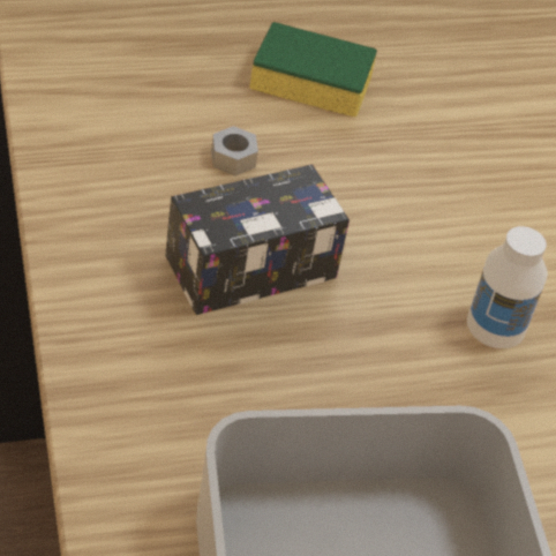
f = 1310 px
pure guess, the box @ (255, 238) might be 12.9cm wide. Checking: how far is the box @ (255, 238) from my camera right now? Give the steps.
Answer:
Real size ≈ 9.6 cm
Edges: (242, 180), (272, 295)
Size in pixels = √((272 - 242)² + (295 - 180)²) = 119 px
Depth = focal length × real size / size in pixels = 1310 × 9.6 / 119 = 105.7 cm
